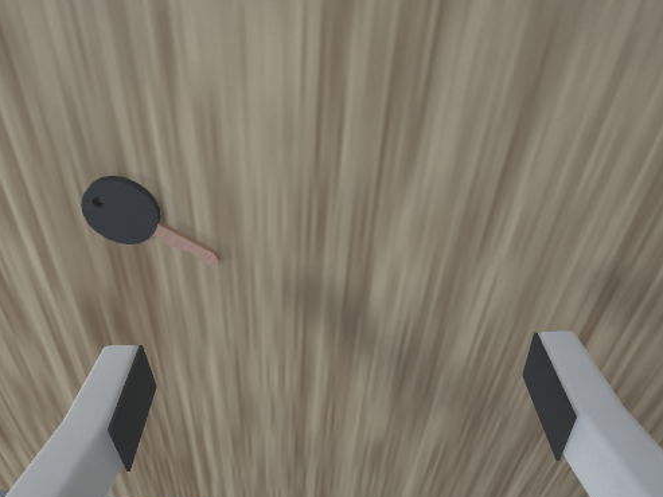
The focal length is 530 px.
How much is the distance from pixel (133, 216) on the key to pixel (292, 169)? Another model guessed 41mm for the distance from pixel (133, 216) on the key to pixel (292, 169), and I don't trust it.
60mm
